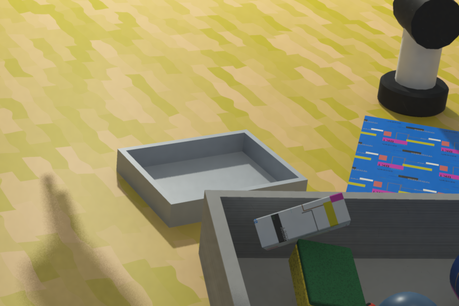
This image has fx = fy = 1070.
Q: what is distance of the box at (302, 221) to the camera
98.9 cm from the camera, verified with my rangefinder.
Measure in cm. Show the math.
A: Distance from the camera = 98.9 cm (your figure)
No estimate is needed, so the answer is 98.9 cm.
